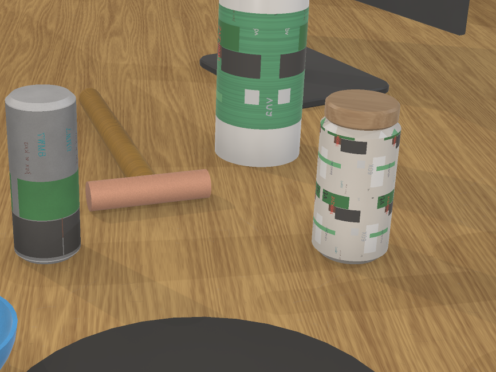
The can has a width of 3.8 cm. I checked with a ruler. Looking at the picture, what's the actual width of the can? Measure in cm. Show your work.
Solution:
Physical span = 3.8 cm (from the question)
So the width is 3.8 cm.
